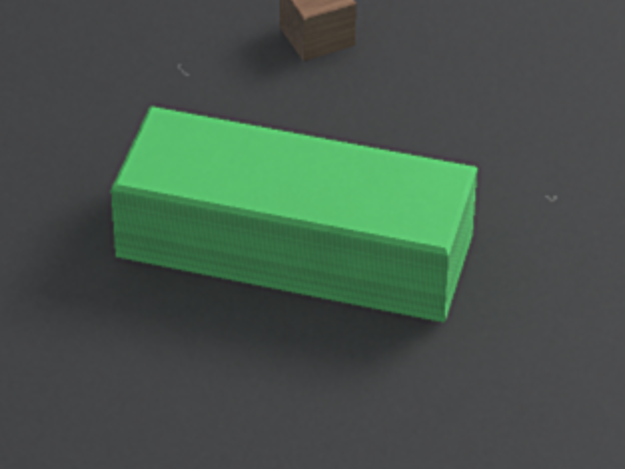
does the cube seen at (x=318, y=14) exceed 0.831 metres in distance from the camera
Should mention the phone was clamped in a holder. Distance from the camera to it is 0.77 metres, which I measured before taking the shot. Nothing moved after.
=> No.
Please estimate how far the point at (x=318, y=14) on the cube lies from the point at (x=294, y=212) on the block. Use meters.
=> 0.099
